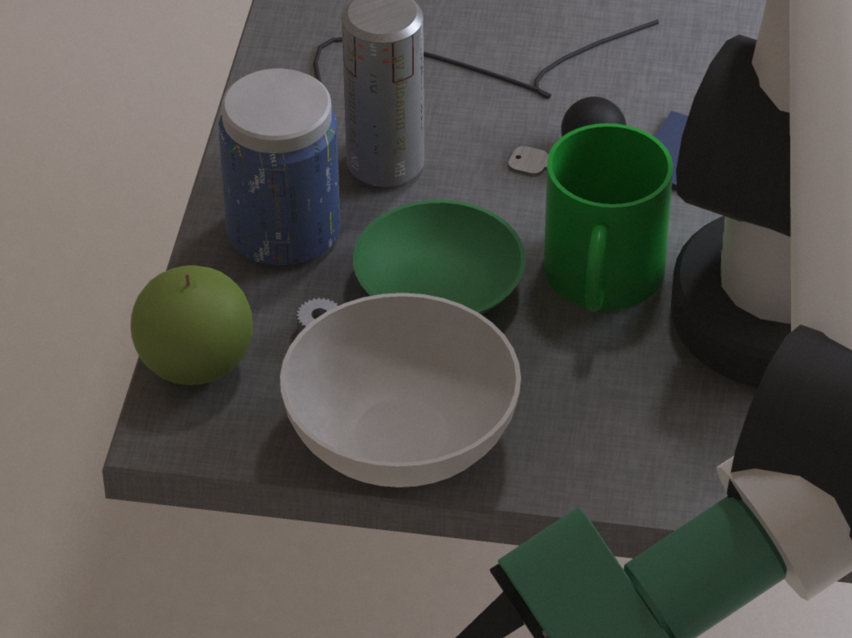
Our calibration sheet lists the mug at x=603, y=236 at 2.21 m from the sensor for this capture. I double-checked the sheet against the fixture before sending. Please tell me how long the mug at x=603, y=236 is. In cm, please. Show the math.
Distance ≈ 221.0 cm, as given
Endpoints: (604, 308), (611, 123)
Size in the image = √((611 - 604)² + (308 - 123)²) = 185 px
Focal length ≈ 2870 px
Actual size = distance × size in the image / focal length = 221.0 × 185 / 2870 = 14.2 cm
